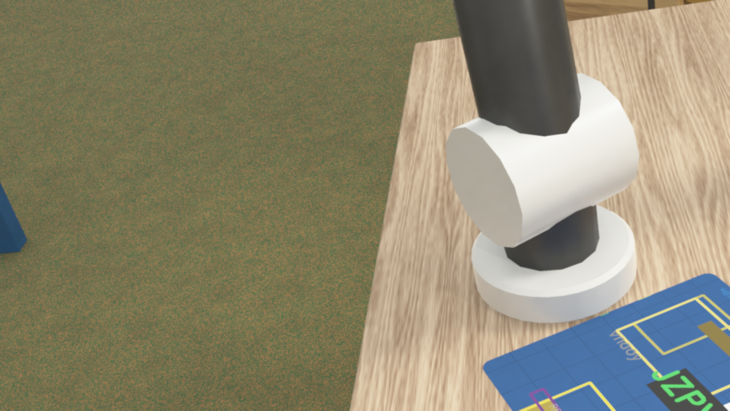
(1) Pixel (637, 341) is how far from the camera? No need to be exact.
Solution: 77 centimetres
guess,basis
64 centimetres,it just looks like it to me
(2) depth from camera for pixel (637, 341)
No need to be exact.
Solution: 77 centimetres
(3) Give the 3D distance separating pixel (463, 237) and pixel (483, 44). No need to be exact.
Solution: 26 centimetres
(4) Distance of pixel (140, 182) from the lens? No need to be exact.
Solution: 254 centimetres
